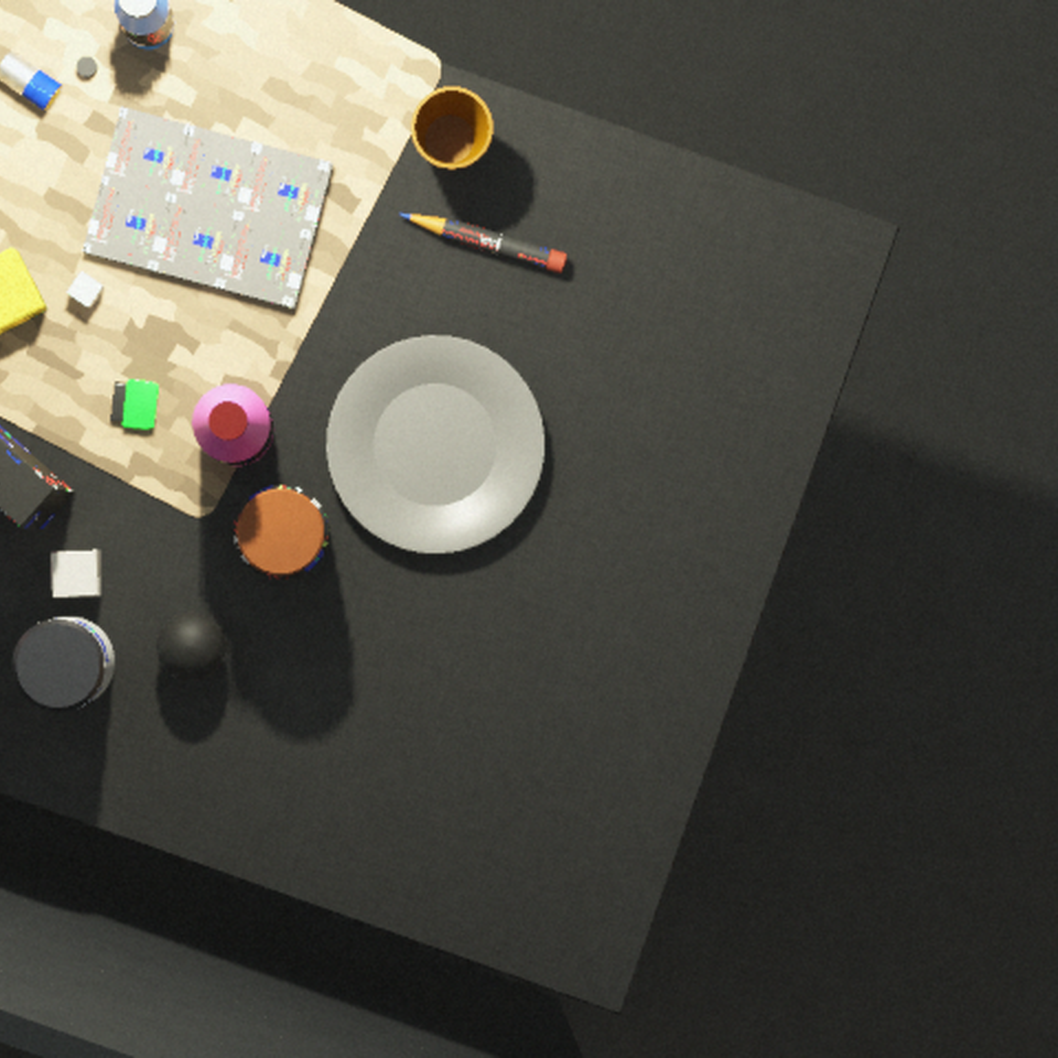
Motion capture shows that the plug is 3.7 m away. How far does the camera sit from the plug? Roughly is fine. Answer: 3.7 m.
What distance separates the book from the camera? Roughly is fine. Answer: 3.7 m.
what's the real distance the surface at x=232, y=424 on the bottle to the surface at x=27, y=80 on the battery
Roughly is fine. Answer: 0.5 m.
